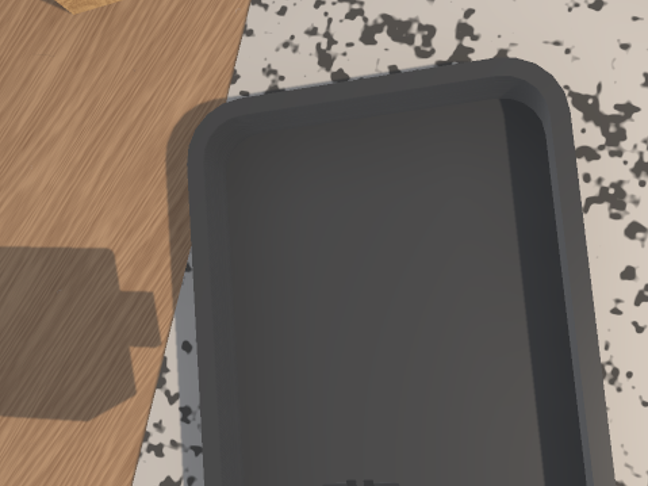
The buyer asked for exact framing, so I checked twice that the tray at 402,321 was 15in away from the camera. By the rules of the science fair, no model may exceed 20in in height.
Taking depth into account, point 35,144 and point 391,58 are 8.2in apart.
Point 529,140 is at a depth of 14.9in.
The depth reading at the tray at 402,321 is 15in.
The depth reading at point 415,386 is 14.8in.
